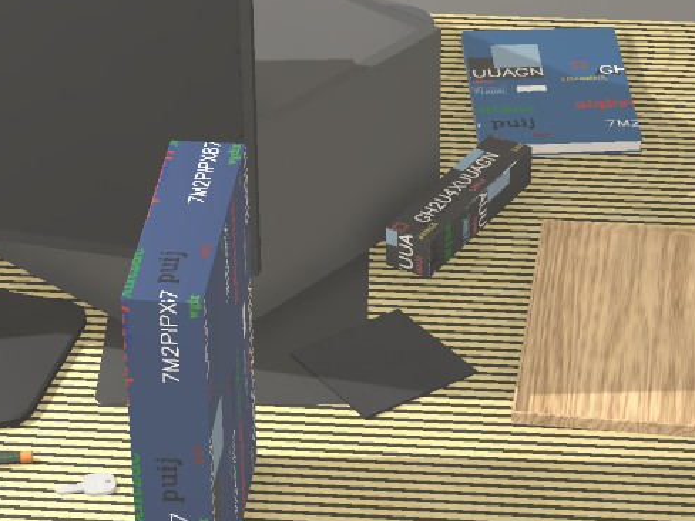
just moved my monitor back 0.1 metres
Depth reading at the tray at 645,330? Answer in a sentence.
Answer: The scene depth at the tray at 645,330 is 2.25 metres.
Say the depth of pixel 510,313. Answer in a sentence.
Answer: Measured from the camera, pixel 510,313 is 2.27 metres away.
